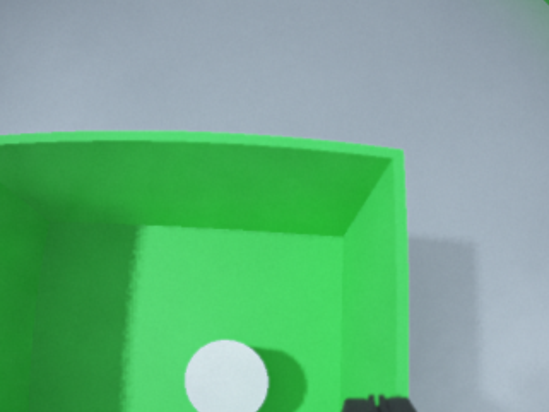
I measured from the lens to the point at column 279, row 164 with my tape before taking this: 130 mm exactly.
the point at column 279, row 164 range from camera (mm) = 130
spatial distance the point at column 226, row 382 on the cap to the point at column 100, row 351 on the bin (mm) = 65
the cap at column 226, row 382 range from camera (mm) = 144
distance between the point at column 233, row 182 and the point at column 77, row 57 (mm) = 165
